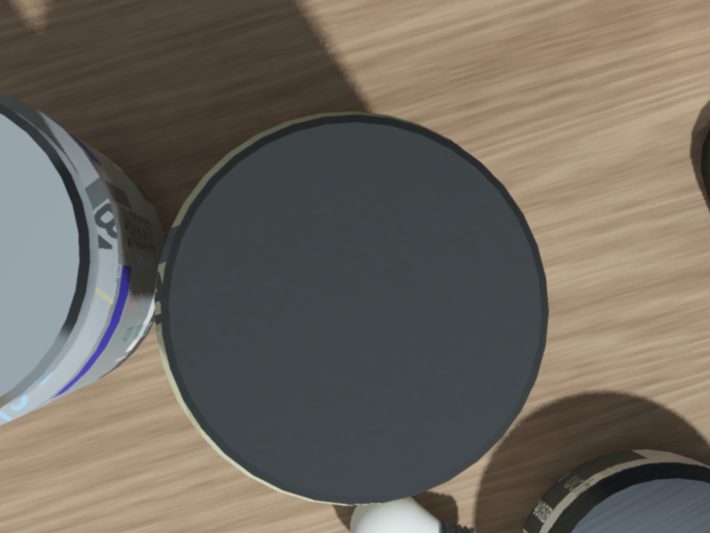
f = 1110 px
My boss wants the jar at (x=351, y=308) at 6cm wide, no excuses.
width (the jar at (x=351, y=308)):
8cm.
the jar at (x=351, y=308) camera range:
23cm.
